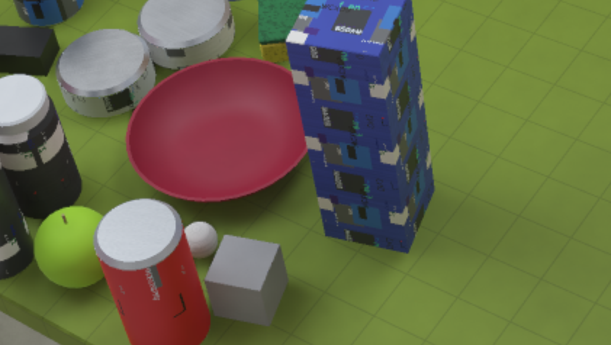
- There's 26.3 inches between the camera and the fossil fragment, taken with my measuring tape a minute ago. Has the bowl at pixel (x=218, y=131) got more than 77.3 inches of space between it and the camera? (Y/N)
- N
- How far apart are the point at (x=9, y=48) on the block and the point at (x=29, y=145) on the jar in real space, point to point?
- roughly 8.2 inches
